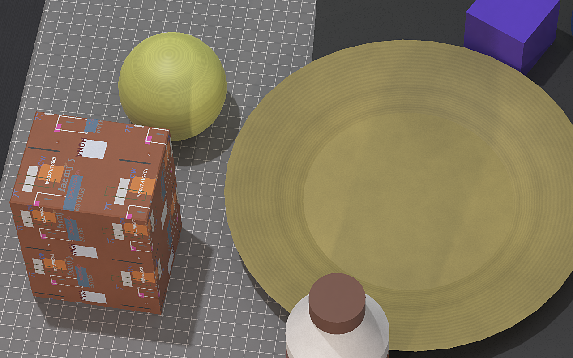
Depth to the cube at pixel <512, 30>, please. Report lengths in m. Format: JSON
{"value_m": 1.299}
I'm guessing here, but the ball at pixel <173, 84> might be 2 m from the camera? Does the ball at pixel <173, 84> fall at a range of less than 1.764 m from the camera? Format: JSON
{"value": true}
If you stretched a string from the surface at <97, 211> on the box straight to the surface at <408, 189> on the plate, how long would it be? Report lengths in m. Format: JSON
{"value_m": 0.216}
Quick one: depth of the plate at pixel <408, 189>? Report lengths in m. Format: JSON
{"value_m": 1.284}
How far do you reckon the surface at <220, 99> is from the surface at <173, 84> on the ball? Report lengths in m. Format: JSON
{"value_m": 0.035}
